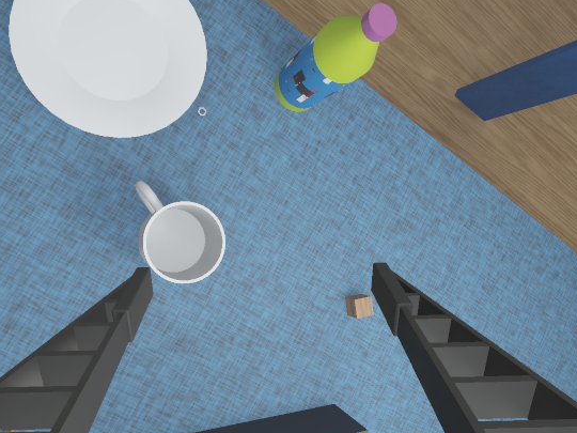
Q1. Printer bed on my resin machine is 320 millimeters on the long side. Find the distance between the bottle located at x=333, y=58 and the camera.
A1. 448 millimeters.

